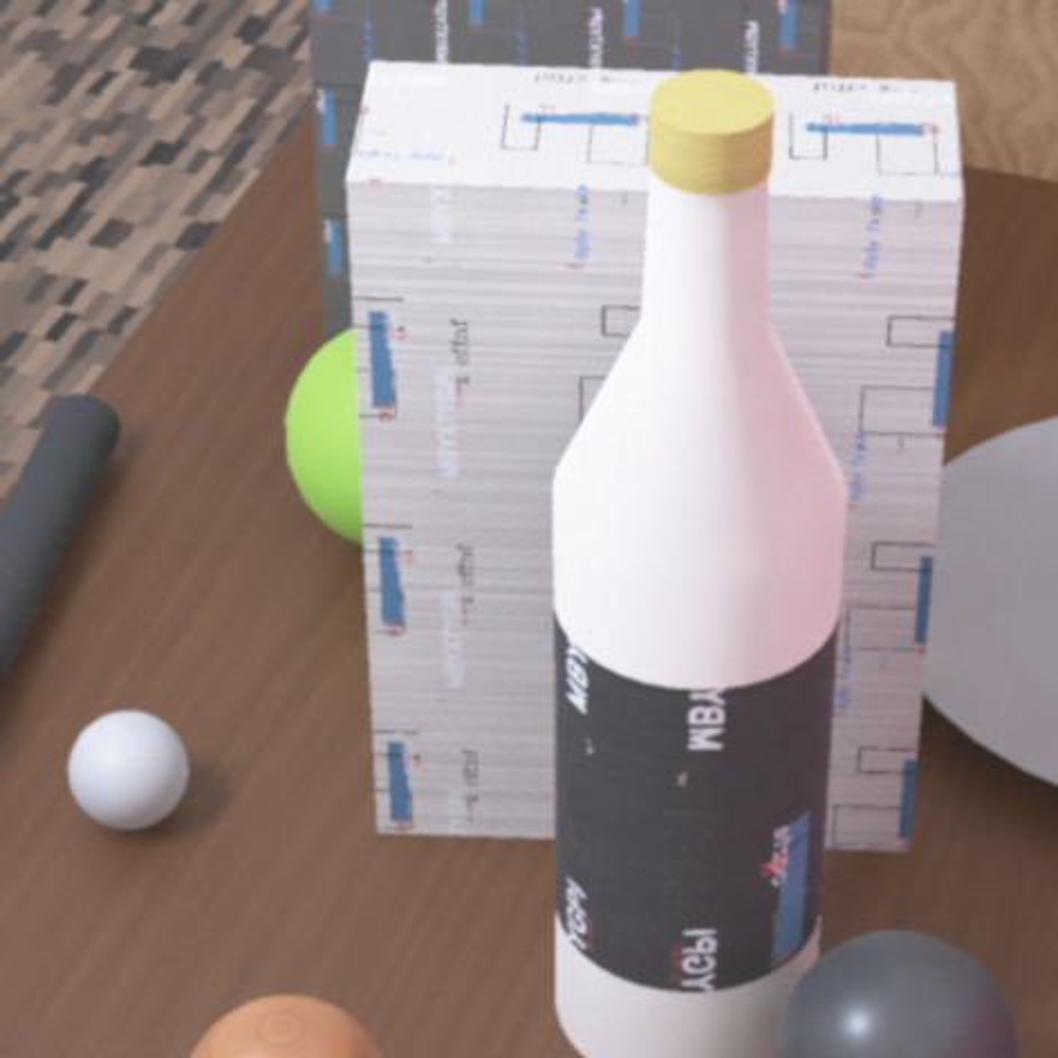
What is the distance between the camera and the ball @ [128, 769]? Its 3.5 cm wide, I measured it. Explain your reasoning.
Actual size ≈ 3.5 cm (as stated)
Endpoints: (70, 769), (187, 769)
Size in the image = 187 - 70 = 117 px
Focal length ≈ 3330 px
Depth = focal length × actual size / size in the image = 3330 × 3.5 / 117 = 99.6 cm
